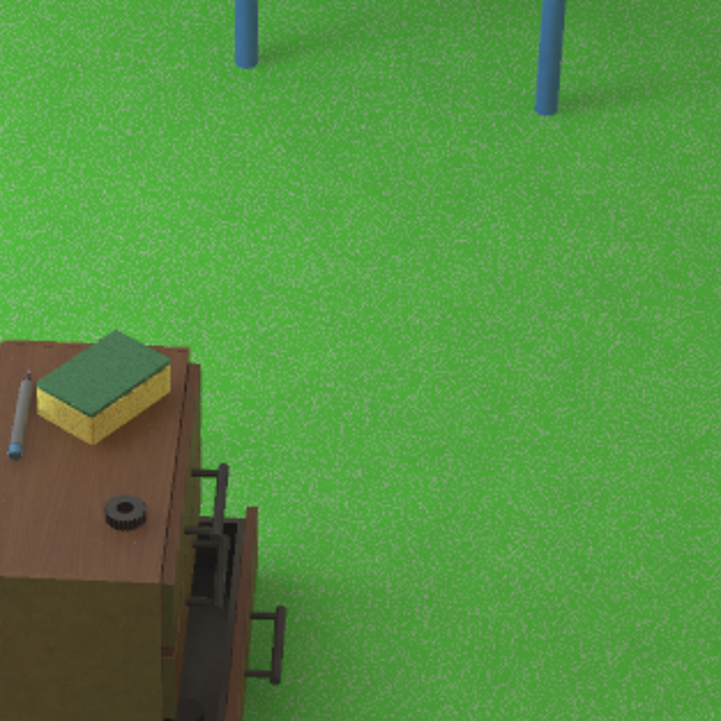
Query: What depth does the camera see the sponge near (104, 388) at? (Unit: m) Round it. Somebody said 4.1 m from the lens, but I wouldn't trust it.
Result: Around 3.1 m
